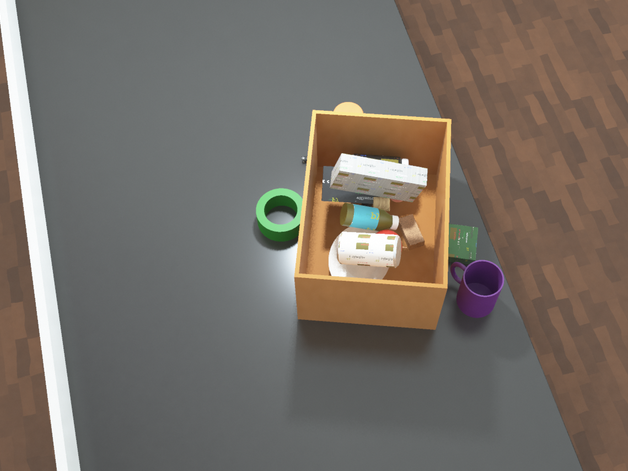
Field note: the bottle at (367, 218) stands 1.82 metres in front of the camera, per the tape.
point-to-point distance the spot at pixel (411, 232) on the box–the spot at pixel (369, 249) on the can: 0.26 metres
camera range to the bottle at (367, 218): 1.82 metres
